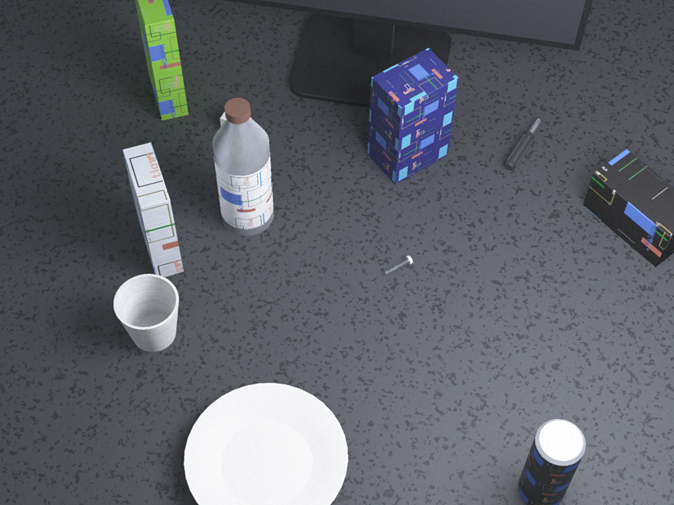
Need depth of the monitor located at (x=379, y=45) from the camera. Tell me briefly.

About 5.4 feet.

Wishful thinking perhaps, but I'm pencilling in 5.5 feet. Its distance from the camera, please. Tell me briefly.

Its depth is about 5.4 feet.

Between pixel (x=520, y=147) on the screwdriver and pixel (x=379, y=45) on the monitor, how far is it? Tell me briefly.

I'd say 0.8 feet.

